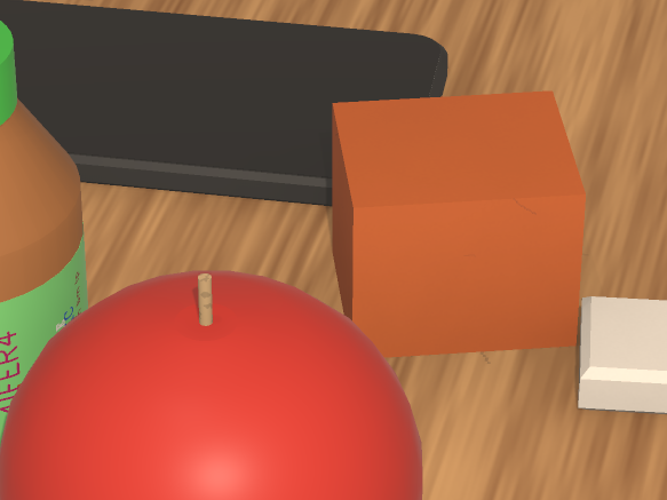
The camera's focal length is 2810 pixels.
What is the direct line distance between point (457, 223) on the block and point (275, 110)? 10.3 cm
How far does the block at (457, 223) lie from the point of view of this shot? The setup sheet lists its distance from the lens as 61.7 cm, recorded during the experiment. 61.7 cm
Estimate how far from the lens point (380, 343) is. 63.4 cm
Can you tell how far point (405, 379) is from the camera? 63 cm
